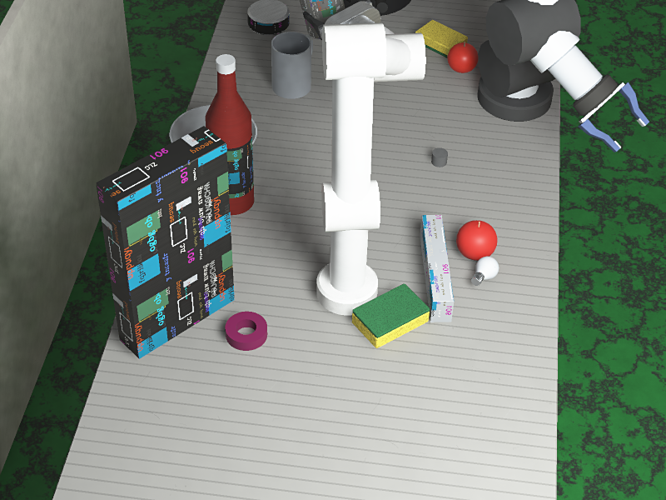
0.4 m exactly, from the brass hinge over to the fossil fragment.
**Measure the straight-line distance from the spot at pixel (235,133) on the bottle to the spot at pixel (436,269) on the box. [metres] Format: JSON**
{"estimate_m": 0.39}

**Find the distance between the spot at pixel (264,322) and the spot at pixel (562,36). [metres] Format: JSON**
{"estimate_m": 0.68}

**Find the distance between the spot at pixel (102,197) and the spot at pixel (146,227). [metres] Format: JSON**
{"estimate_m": 0.08}

